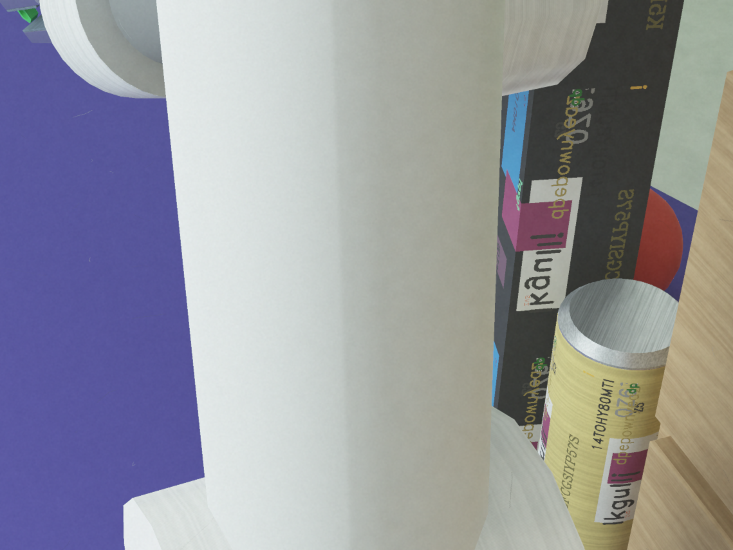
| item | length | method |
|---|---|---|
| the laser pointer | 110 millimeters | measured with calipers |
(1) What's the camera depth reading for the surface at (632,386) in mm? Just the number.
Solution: 548
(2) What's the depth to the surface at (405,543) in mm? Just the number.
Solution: 349
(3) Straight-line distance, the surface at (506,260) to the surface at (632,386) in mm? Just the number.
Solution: 85
